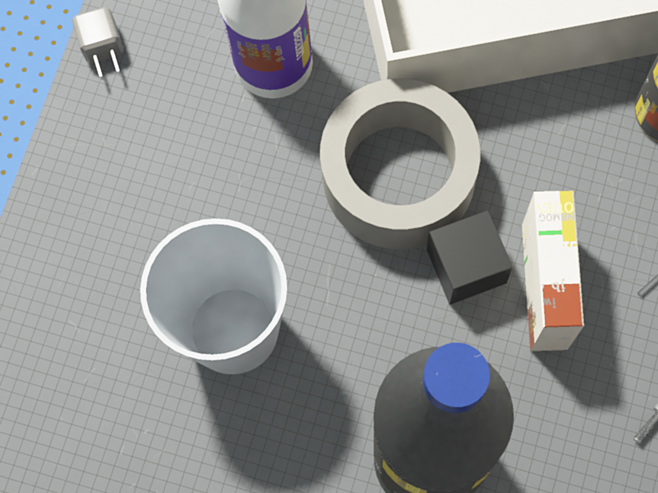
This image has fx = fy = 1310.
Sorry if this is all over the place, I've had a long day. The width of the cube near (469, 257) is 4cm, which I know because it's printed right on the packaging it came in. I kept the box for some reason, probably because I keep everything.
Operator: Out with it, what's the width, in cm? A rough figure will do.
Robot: 4
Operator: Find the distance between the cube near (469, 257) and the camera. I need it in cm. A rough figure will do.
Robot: 70
